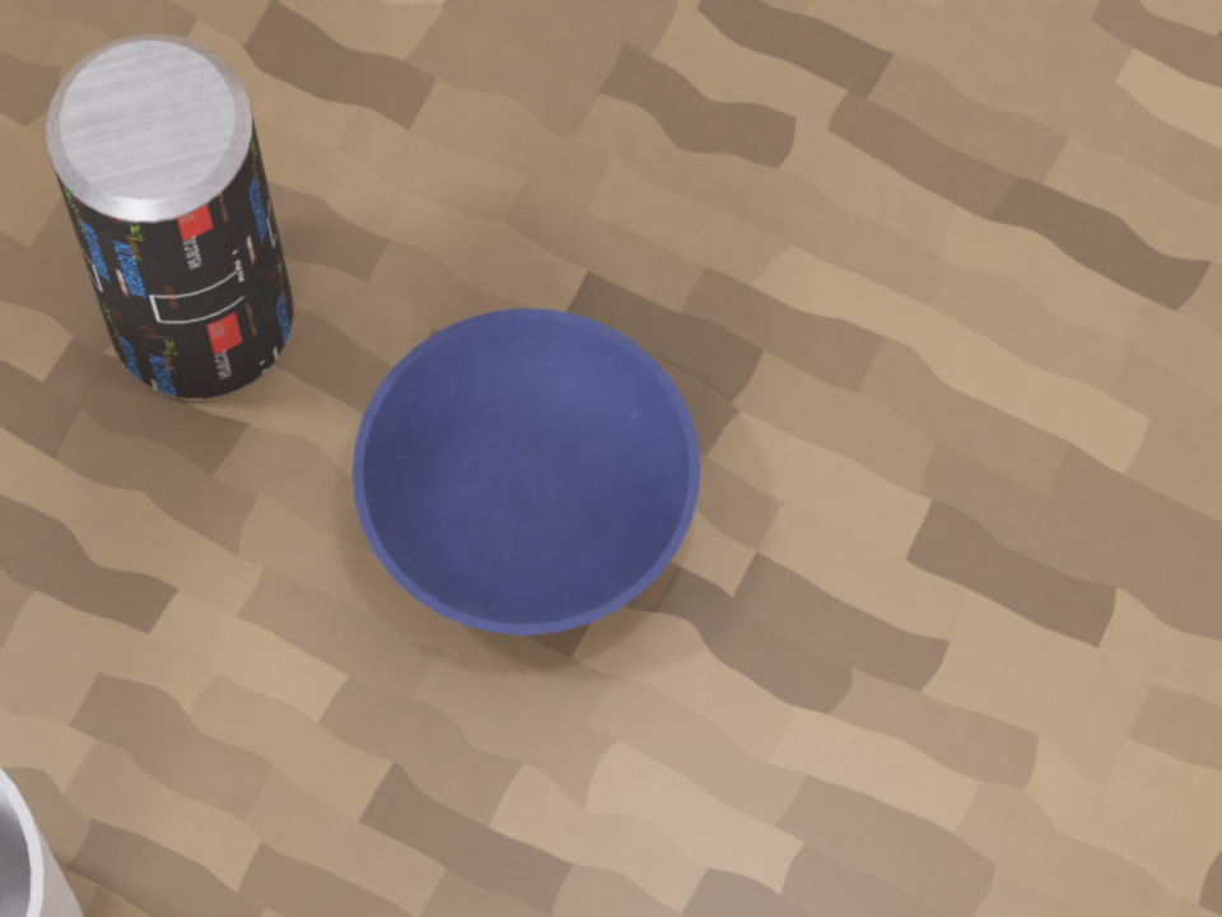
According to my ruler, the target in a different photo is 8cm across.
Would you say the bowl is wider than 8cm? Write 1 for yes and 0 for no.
1

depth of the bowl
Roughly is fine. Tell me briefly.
The camera is 118cm from the bowl.

